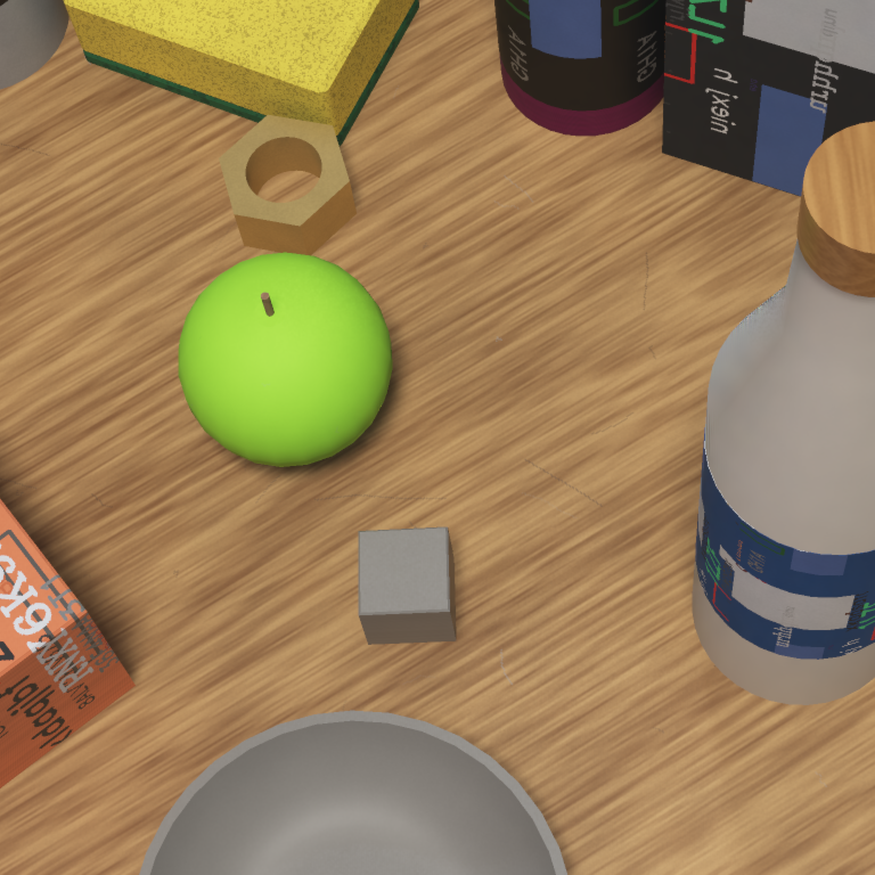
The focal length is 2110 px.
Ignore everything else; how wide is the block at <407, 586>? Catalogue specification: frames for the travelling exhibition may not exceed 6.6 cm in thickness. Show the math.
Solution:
Distance from the camera ≈ 60.6 cm
Endpoints: (359, 587), (453, 583)
Span in pixels = √((453 - 359)² + (587 - 583)²) = 94 px
True span = distance from the camera · span in pixels / focal length = 60.6 · 94 / 2110 = 2.7 cm
